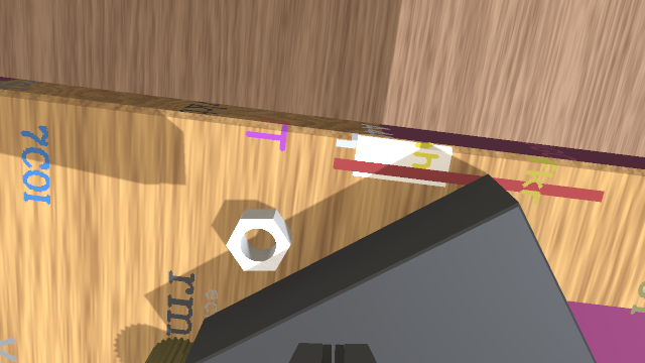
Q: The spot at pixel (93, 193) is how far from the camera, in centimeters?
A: Roughly 18.1 cm
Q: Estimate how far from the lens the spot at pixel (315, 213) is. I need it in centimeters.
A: Roughly 18.1 cm
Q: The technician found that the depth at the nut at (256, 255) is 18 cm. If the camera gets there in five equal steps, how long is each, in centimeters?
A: 3.6 cm
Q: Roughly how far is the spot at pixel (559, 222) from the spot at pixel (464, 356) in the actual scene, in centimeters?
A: Roughly 6 cm
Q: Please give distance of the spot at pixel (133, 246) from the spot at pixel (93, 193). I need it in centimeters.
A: Roughly 2.4 cm
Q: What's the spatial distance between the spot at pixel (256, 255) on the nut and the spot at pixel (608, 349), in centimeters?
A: Roughly 13.9 cm
